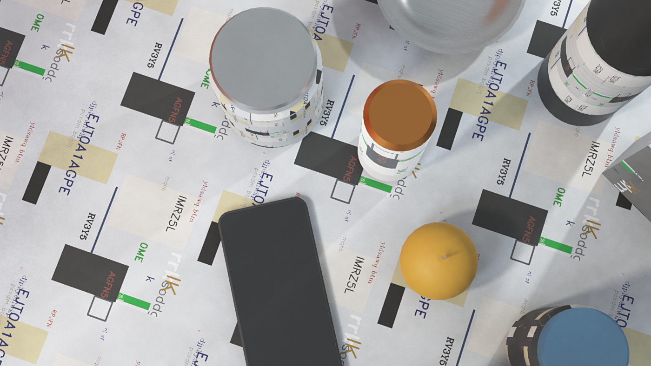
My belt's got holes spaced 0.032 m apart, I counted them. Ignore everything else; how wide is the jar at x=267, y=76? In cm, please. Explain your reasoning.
Depth ~ 65.4 cm
Opposite edges: (209, 79), (322, 75)
Size in the image = sqrt((322 - 209)**2 + (79 - 75)**2) = 113 px
Focal length ~ 880 px
Actual size = depth * size in the image / focal length = 65.4 * 113 / 880 = 8.4 cm
